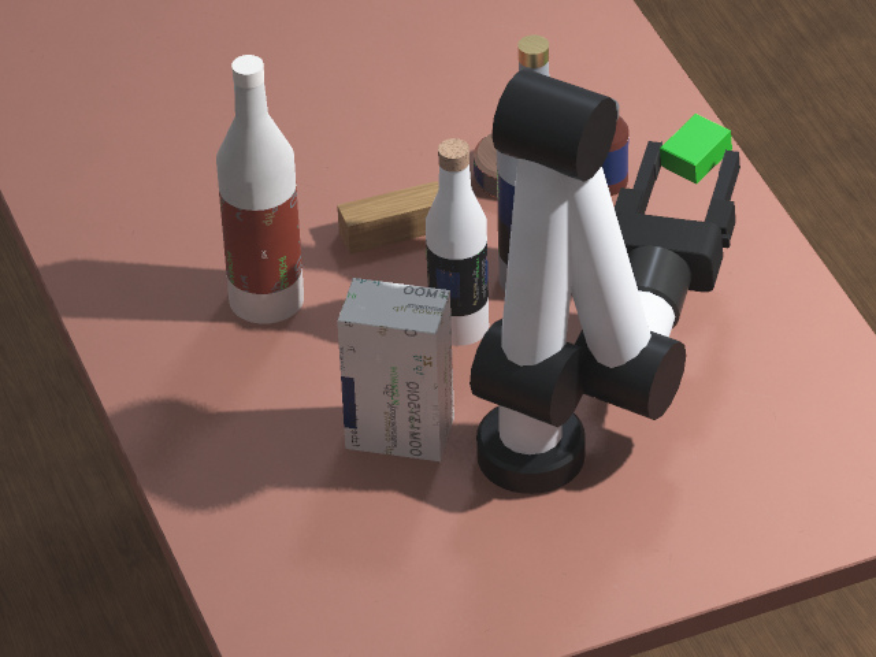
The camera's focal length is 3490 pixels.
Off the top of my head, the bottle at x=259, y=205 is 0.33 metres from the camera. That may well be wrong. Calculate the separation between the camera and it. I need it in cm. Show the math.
Actual size: about 7.5 cm
Endpoints: (219, 192), (295, 186)
Size in the image = sqrt((295 - 219)^2 + (192 - 186)^2) = 76 px
Distance = focal length * actual size / size in the image = 3490 * 7.5 / 76 = 344.4 cm
